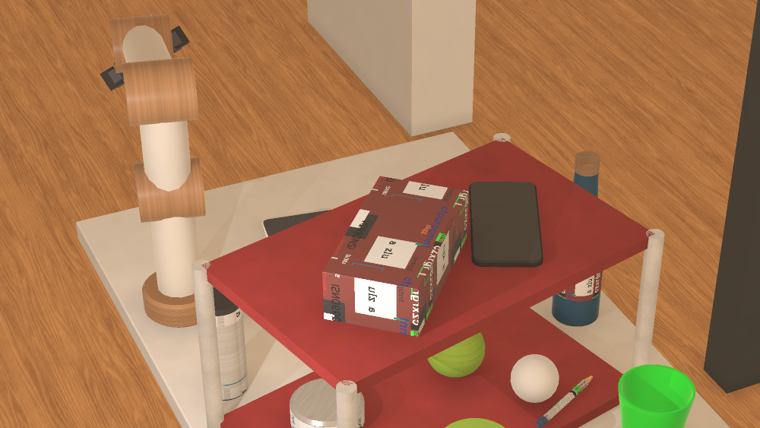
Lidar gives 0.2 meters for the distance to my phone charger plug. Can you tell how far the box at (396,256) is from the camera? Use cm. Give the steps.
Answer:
Actual span: about 11.3 cm
Opposite edges: (347, 231), (445, 279)
Span in pixels = sqrt((445 - 347)^2 + (279 - 231)^2) = 109 px
Focal length: about 1650 px
Distance from the camera = focal length * actual span / span in pixels = 1650 * 11.3 / 109 = 171.1 cm
